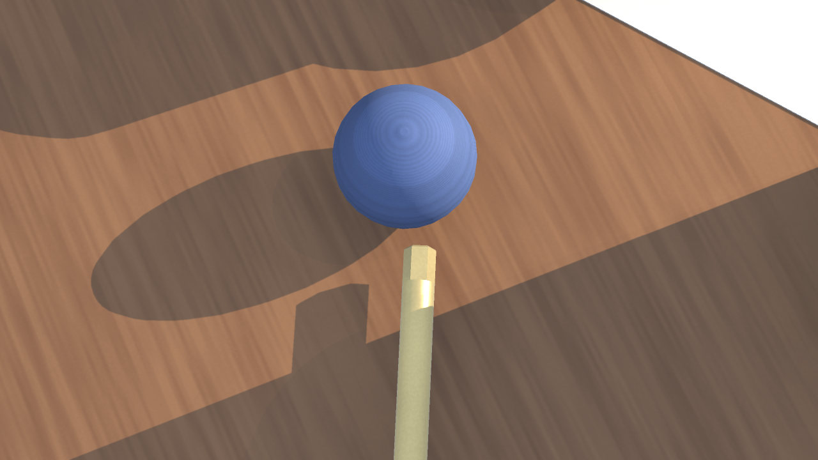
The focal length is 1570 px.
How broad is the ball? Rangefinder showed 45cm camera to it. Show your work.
Distance from the camera ≈ 45.0 cm, as given
Edge pixels: (353, 105), (455, 207)
Apparent span = sqrt((455 - 353)^2 + (207 - 105)^2) = 144 px
Actual span = distance from the camera * apparent span / focal length = 45.0 * 144 / 1570 = 4.1 cm
